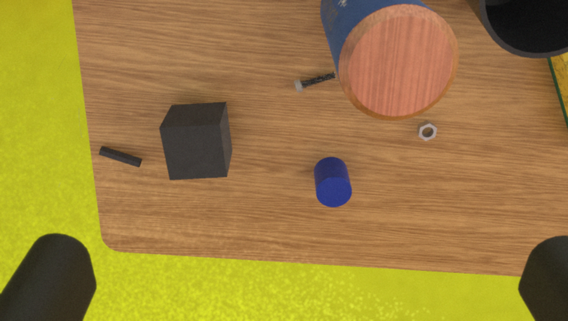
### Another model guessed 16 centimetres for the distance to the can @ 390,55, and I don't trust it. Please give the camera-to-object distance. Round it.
The distance from the camera to the can @ 390,55 is 21 centimetres.

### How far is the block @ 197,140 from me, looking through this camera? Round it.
Measured from the camera, the block @ 197,140 is 33 centimetres away.

